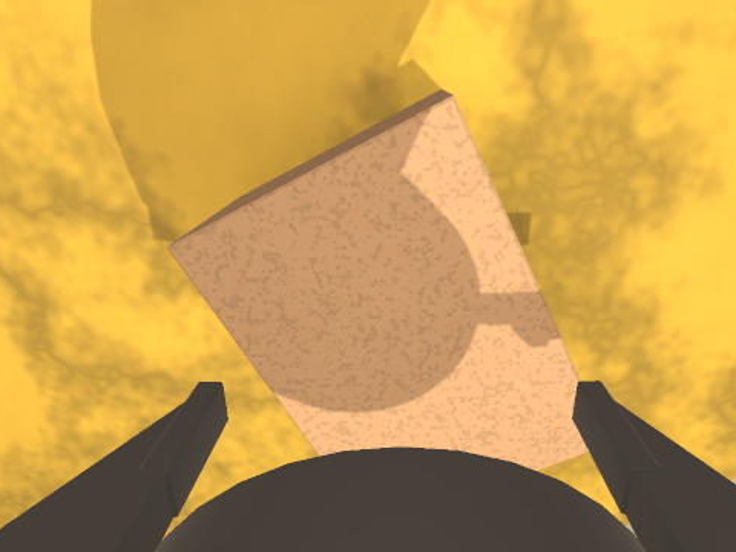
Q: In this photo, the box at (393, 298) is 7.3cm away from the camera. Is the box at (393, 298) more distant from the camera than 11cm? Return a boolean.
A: false
